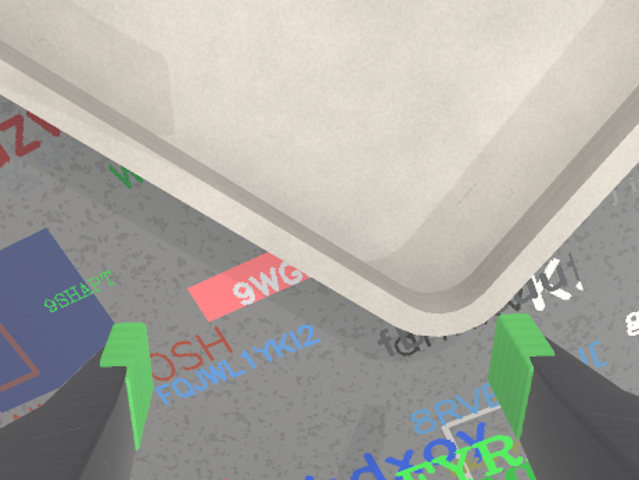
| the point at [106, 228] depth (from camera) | 166 mm. |
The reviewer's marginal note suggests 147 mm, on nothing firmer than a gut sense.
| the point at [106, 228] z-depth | 166 mm. |
